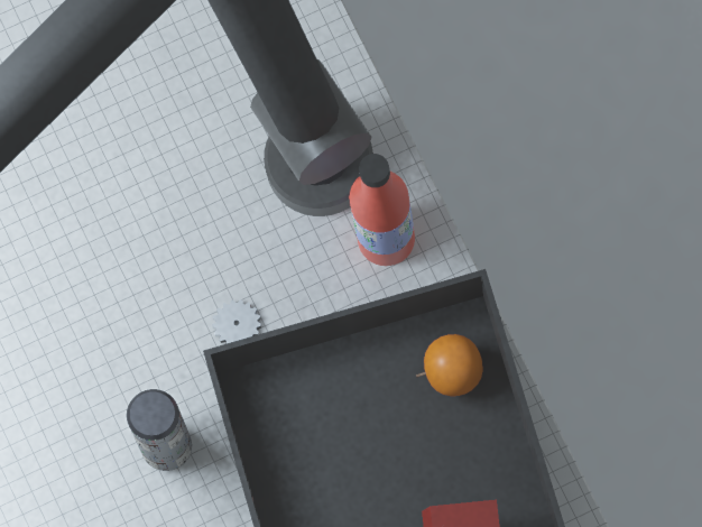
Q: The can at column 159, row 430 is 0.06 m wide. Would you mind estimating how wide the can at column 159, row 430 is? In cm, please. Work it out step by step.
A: Actual span ≈ 6.0 cm (given)
So the width is 6.0 cm.
